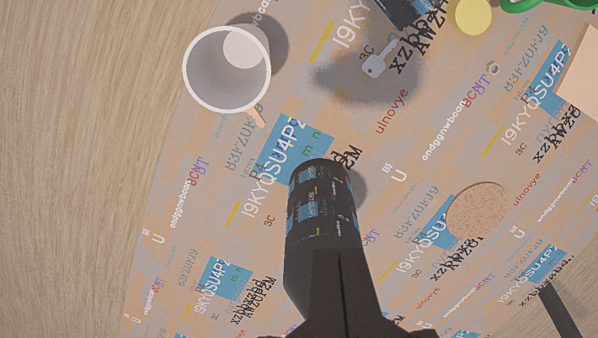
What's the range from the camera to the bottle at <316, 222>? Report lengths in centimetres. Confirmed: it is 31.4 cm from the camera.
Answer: 31.4 cm
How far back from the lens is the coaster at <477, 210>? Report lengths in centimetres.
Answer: 44.5 cm
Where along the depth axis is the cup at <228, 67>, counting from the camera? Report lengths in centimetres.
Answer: 34.6 cm
